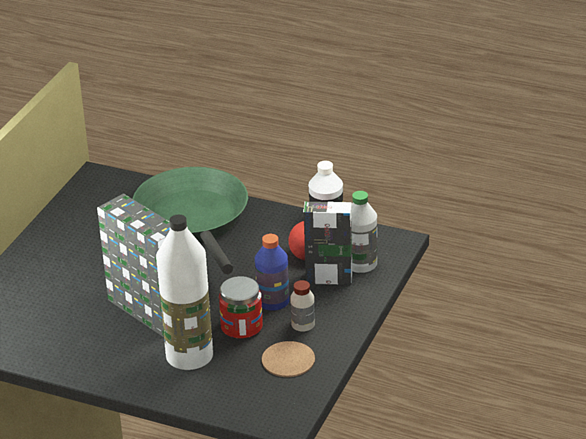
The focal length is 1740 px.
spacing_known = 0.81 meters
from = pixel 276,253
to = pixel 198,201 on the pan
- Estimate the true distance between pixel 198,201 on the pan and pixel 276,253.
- The segment joining pixel 198,201 on the pan and pixel 276,253 has a length of 0.81 meters.
